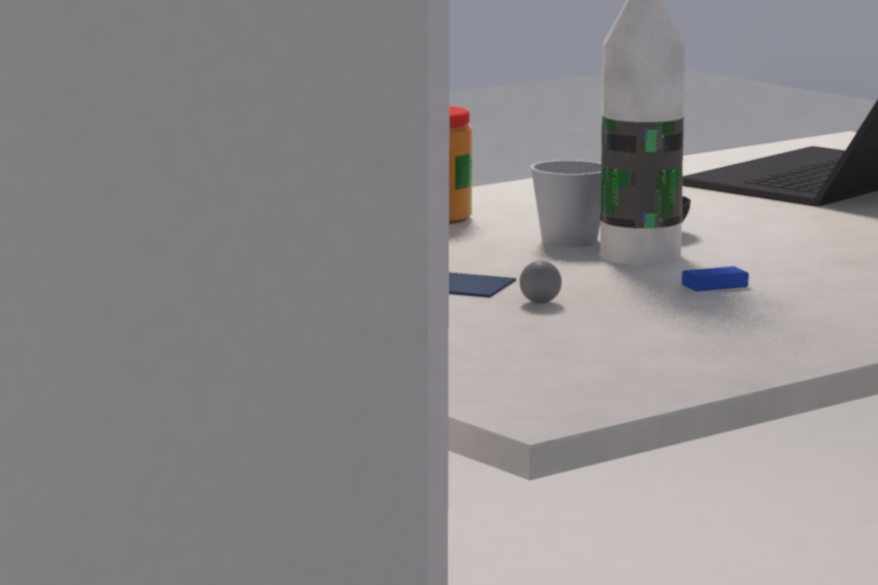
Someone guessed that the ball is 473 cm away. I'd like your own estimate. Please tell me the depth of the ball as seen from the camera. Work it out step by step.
Actual span ~ 4.2 cm
Edge pixels: (525, 266), (555, 296)
Apparent span = sqrt((555 - 525)**2 + (296 - 266)**2) = 42 px
Focal length ~ 2490 px
Distance = focal length * actual span / apparent span = 2490 * 4.2 / 42 = 249.0 cm
